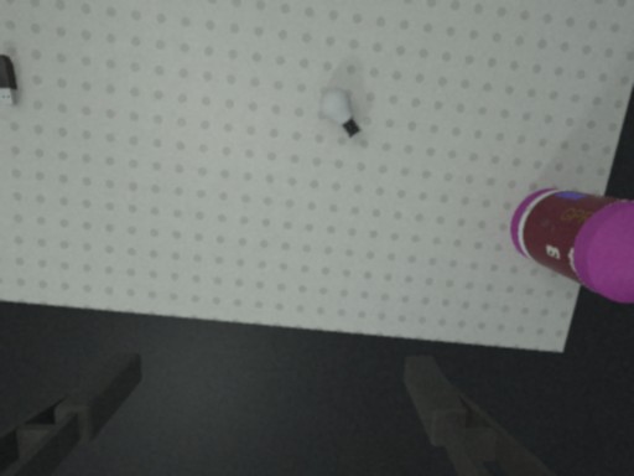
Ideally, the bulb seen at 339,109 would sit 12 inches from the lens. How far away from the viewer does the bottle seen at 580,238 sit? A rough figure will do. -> 11 inches
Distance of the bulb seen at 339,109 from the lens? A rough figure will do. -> 13 inches
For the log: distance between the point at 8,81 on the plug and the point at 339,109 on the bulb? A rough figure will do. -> 11 inches
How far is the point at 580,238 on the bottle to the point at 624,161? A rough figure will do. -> 42 inches
